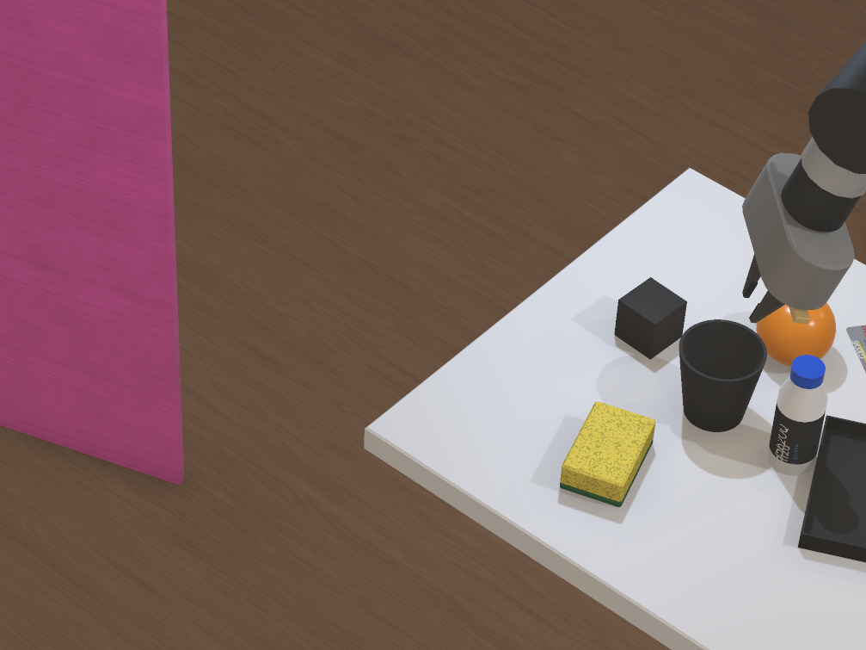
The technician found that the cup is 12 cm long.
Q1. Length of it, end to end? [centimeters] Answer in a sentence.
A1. The answer is 12 cm.

